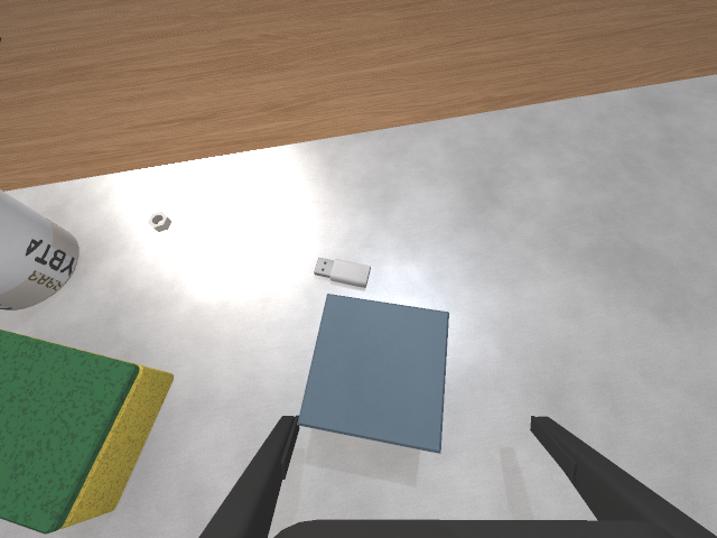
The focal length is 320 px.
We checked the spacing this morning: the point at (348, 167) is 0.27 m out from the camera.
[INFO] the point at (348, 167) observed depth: 0.27 m
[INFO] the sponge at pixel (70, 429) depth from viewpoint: 0.156 m
